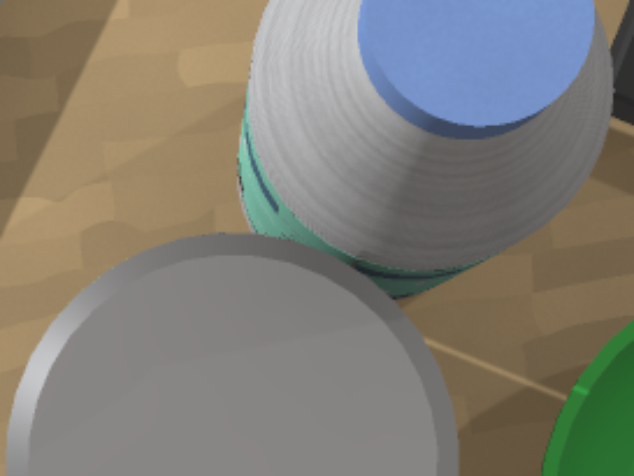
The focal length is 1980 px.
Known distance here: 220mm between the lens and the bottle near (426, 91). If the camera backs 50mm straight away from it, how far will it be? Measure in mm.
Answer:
270mm
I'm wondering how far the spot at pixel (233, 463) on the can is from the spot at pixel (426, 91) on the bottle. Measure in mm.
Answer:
76mm
